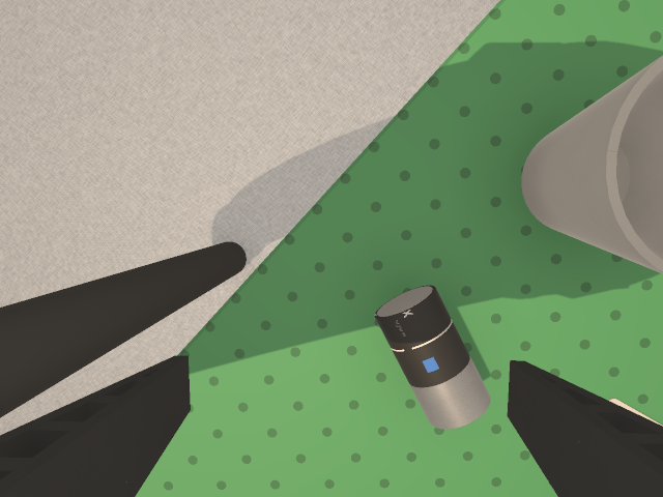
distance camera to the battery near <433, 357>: 7.5 in
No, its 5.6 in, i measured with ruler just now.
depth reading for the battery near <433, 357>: 5.6 in
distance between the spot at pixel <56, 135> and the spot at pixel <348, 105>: 22.6 in
